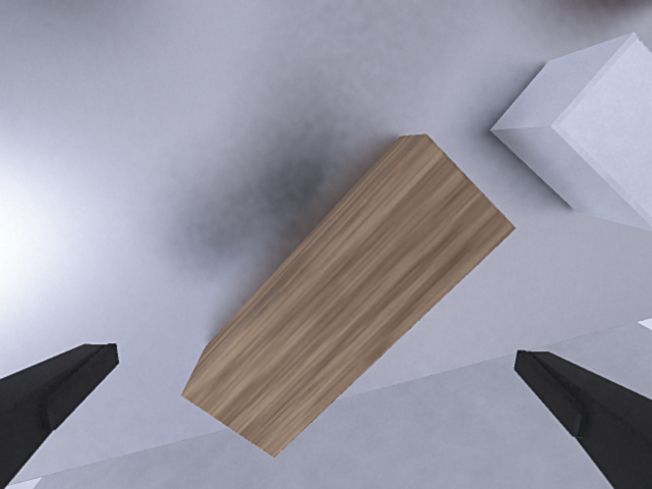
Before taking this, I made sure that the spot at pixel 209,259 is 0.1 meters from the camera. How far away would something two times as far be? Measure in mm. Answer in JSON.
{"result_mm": 200}
